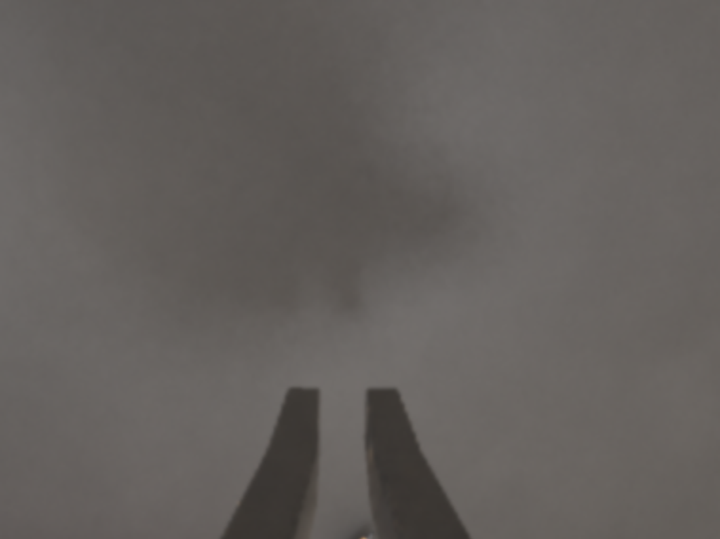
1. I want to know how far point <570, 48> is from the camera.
5.7 inches
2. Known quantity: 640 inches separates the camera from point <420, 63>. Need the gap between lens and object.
640 inches can't be right. It looks like about 5.6 inches.
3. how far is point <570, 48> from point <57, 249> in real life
5.6 inches
